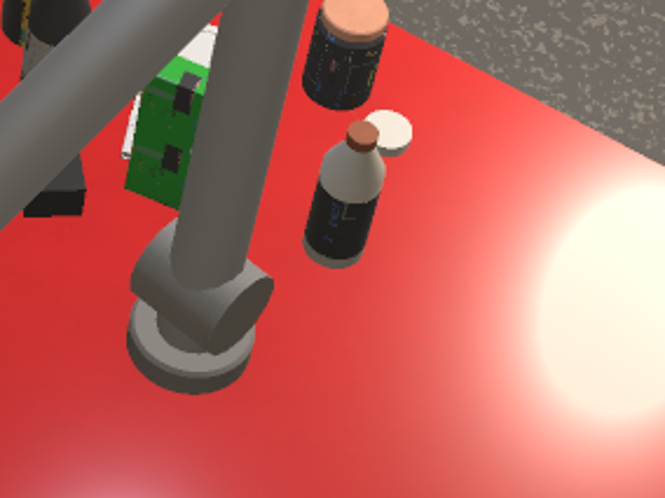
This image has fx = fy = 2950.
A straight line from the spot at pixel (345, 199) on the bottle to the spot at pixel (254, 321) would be 0.16 meters long.
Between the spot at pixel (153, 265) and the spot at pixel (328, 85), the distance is 0.38 meters.
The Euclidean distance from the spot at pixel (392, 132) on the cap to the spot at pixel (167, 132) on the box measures 0.28 meters.
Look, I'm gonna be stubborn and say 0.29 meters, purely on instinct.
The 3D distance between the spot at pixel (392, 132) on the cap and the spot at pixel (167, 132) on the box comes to 0.28 meters.
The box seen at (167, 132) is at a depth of 2.84 meters.
